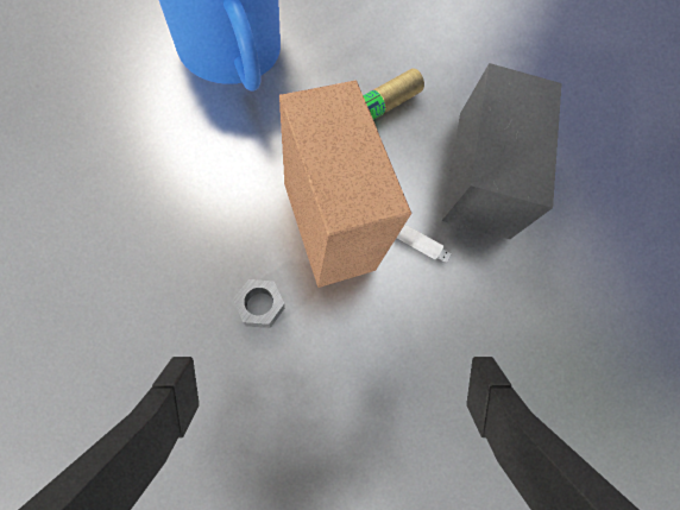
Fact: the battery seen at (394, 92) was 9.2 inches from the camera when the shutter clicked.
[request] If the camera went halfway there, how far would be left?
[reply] 4.6 inches
